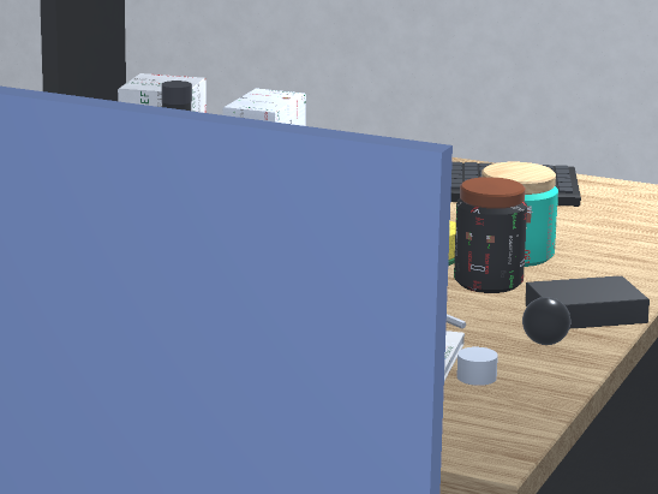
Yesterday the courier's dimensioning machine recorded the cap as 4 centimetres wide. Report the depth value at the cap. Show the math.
Physical size = 4.0 cm, as given
Opposite edges: (458, 366), (496, 366)
Size in pixels = 496 - 458 = 38 px
Focal length ≈ 1860 px
Distance = focal length * physical size / size in pixels = 1860 * 4.0 / 38 = 195.8 cm
